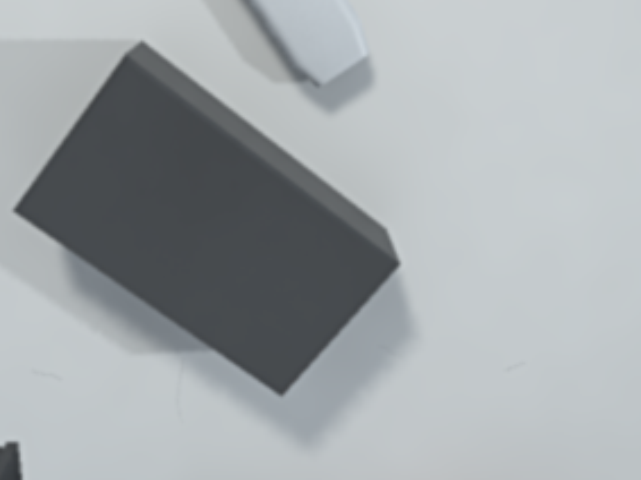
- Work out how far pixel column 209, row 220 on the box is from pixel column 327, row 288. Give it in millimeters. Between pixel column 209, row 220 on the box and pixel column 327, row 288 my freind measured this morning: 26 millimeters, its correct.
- 26 millimeters
